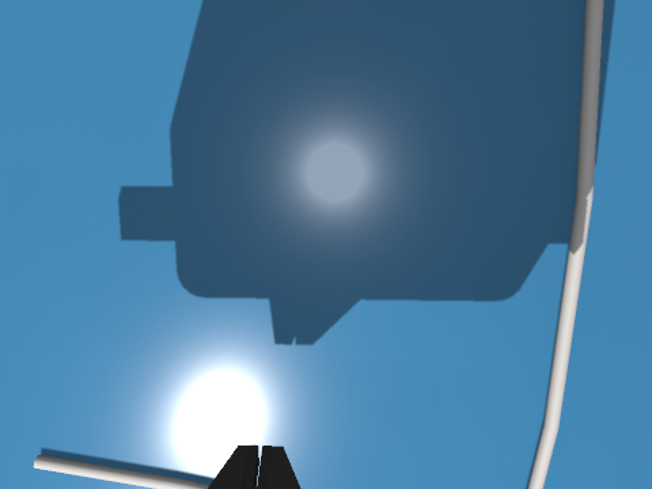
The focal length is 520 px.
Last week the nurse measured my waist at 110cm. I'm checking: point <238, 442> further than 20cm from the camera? No.
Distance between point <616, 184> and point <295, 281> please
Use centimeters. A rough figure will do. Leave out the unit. 8
